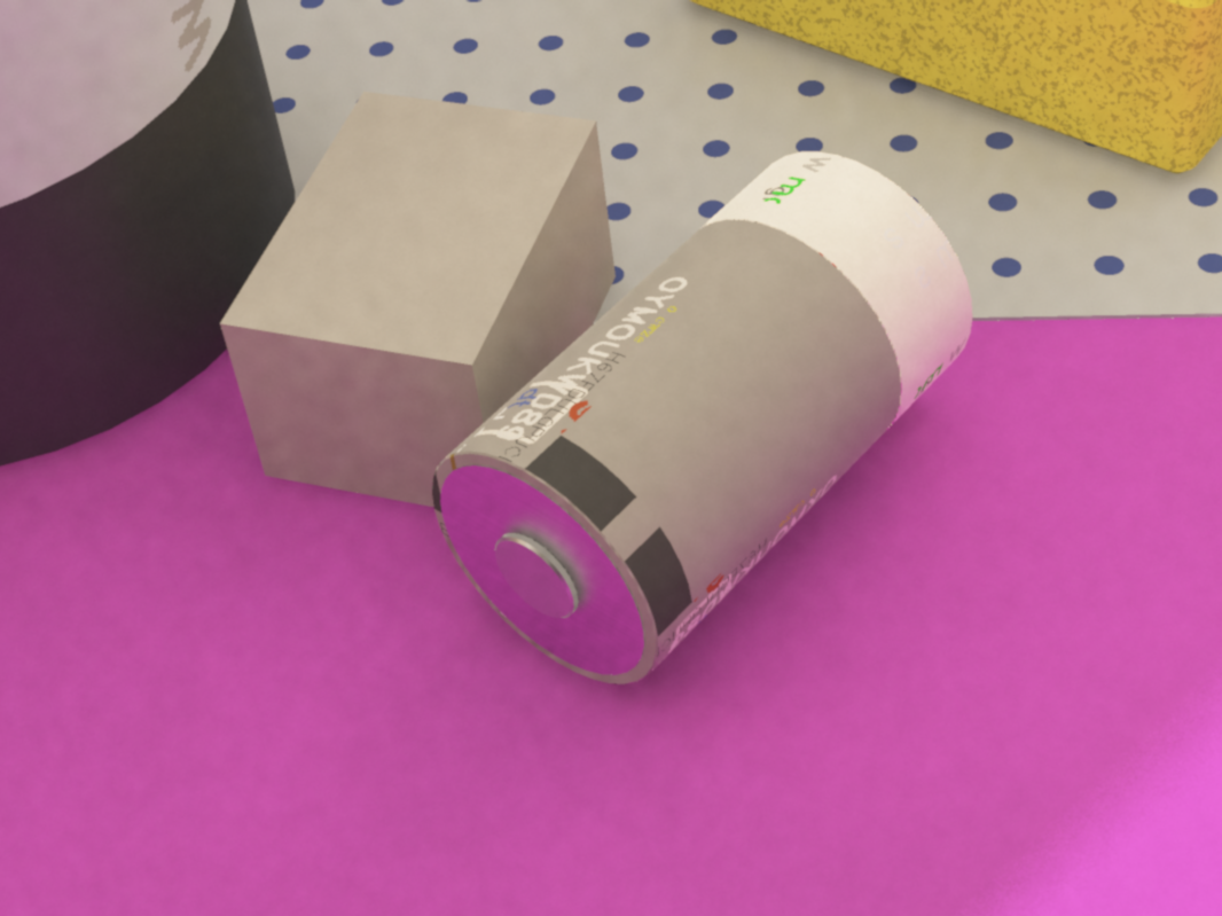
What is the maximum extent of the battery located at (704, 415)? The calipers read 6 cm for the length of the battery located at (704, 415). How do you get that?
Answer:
Actual size ≈ 6.0 cm (as stated)
There's nothing to calculate: the length is 6.0 cm.
